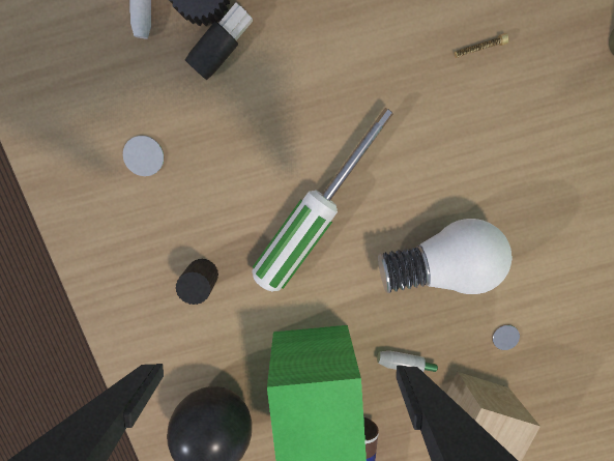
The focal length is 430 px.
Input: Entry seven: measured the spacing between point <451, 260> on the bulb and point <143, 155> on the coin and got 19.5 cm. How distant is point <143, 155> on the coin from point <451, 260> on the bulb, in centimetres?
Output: 19.5 cm
